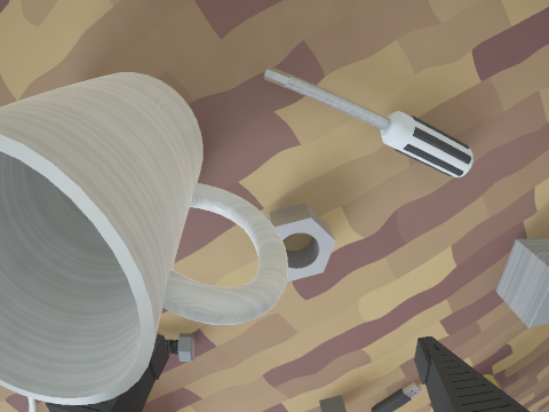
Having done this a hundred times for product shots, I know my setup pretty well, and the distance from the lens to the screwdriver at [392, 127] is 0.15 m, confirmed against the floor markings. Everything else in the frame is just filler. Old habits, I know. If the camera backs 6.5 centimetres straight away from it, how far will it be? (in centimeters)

That comes to 21.5 centimetres.

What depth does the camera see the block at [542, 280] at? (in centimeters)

It's 17.3 centimetres away.

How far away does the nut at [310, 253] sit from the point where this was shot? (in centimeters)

The camera is 18 centimetres from the nut at [310, 253].

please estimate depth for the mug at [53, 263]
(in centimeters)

12 centimetres.

